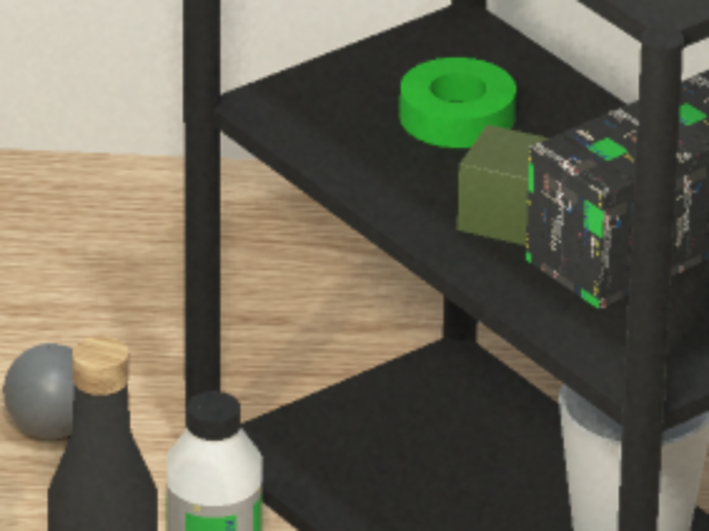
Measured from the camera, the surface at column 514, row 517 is 3.27 m away.
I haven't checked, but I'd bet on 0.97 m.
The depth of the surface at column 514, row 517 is 3.27 m.
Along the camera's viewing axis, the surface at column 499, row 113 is 3.16 m out.
